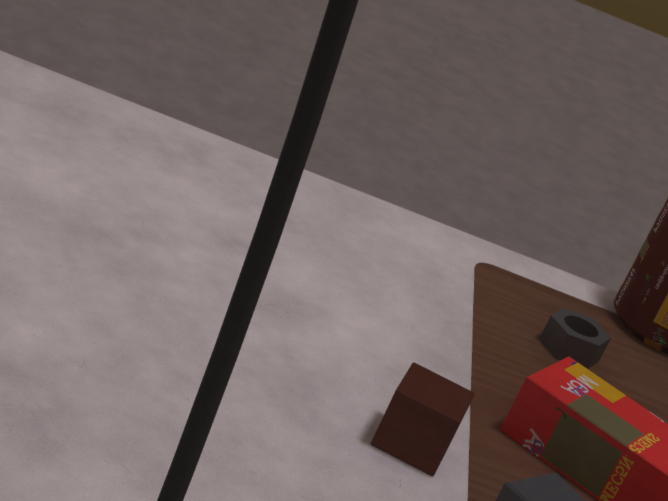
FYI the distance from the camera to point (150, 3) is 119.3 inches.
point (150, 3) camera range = 119.3 inches
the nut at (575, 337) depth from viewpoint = 29.3 inches
